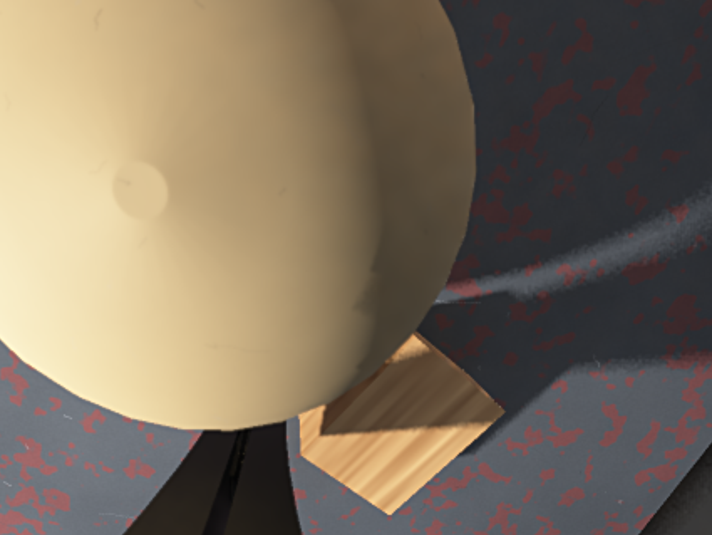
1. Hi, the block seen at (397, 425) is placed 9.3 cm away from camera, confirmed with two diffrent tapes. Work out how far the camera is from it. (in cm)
9.3
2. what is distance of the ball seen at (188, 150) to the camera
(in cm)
2.5
